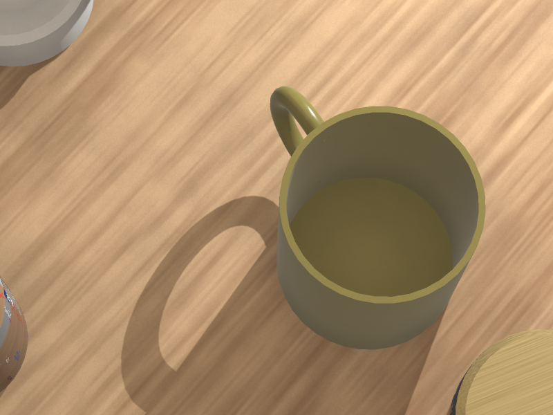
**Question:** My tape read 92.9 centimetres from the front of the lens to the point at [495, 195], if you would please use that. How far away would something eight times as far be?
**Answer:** 743.2 centimetres.

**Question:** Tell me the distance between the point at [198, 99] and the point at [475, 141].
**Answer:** 17 centimetres.

